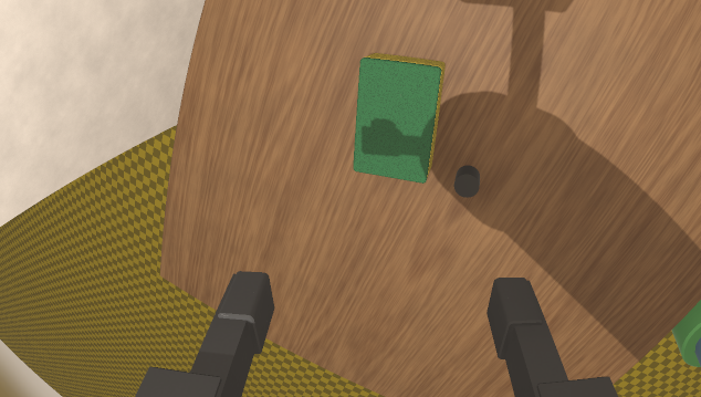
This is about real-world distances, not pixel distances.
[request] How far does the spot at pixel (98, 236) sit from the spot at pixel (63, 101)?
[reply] 1631 millimetres
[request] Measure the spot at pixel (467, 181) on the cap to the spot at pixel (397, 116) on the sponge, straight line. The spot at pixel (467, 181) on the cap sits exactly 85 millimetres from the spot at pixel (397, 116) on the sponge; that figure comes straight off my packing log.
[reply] 85 millimetres
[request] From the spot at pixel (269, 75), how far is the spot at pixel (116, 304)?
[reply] 2302 millimetres
